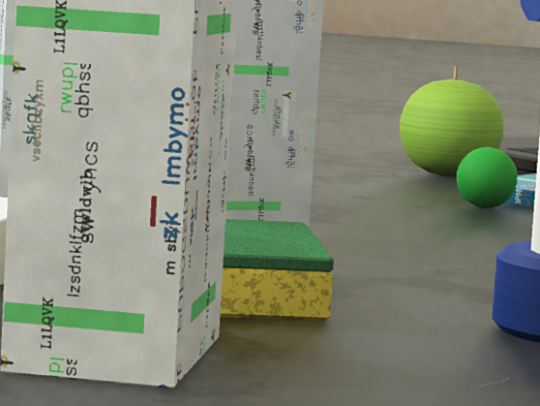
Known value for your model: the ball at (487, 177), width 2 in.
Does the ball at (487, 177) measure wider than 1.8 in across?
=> Yes.
